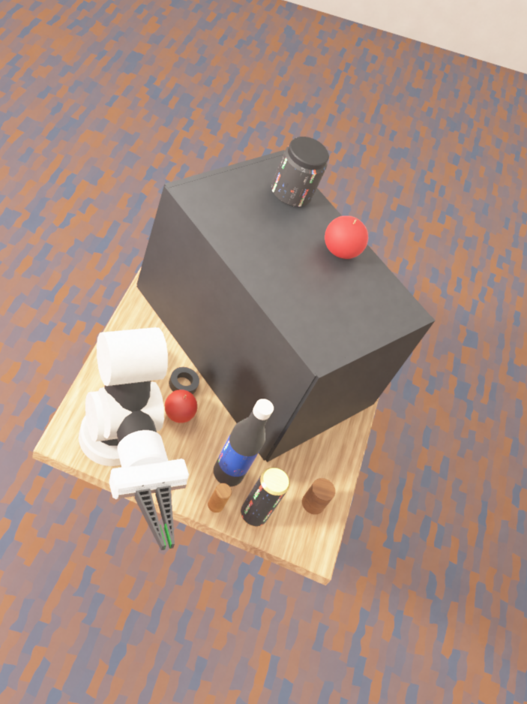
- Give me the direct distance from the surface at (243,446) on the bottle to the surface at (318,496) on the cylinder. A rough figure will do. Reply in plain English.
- About 0.2 metres.
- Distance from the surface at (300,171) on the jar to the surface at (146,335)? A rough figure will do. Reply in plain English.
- My estimate is 0.5 metres.
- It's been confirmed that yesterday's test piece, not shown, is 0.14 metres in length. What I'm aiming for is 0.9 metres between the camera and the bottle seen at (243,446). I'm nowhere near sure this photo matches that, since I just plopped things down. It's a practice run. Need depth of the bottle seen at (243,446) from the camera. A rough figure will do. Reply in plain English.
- 1.5 metres, roughly.
